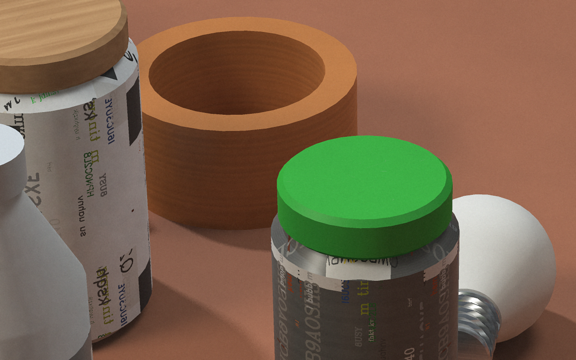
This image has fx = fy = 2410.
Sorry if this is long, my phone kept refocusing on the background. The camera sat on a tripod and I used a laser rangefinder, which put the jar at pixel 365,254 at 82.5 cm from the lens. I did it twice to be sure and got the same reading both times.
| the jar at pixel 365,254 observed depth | 82.5 cm |
